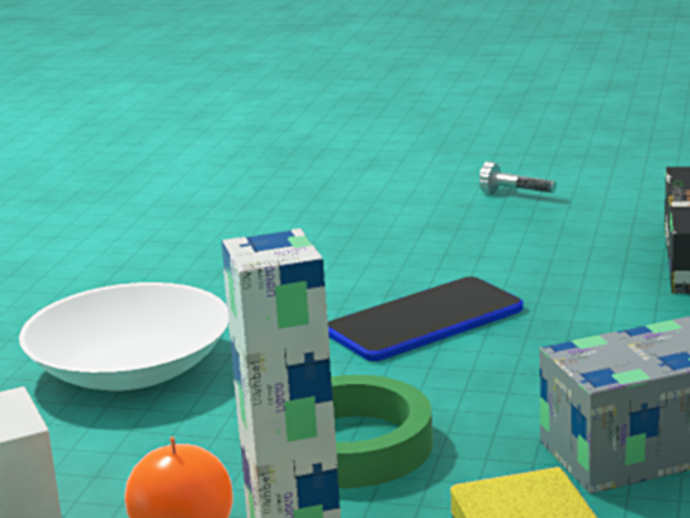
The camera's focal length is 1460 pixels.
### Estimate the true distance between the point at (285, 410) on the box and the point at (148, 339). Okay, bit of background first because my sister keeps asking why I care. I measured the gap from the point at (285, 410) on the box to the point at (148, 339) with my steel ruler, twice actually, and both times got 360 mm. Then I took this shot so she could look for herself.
360 mm.

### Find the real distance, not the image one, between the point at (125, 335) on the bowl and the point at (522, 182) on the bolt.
414 mm.

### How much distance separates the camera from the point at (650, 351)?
874 mm.

